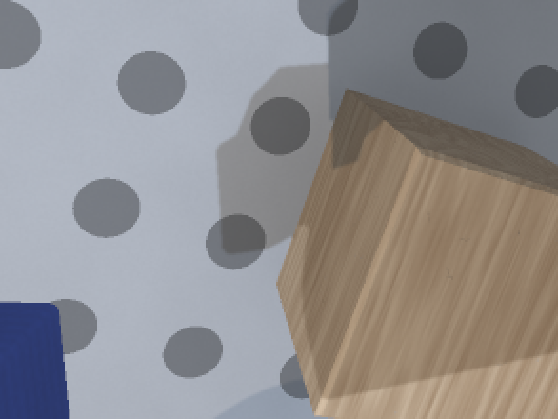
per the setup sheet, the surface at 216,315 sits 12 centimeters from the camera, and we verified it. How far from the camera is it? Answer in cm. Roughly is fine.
12 centimeters

